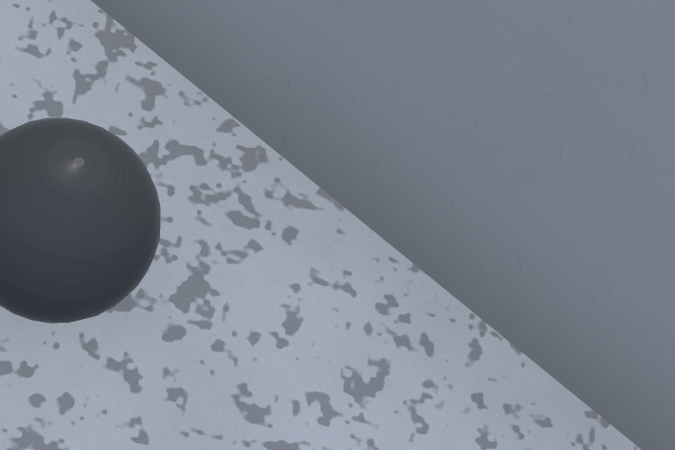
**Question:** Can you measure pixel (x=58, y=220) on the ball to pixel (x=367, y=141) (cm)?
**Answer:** 8 cm

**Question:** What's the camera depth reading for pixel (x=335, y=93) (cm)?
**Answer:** 43 cm

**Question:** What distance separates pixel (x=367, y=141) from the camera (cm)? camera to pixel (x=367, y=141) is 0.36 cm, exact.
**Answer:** I think there's been a mix-up: it looks like 43 cm, not 0.36 cm.

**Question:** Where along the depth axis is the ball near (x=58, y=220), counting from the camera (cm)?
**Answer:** 38 cm

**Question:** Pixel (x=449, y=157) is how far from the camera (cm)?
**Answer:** 42 cm

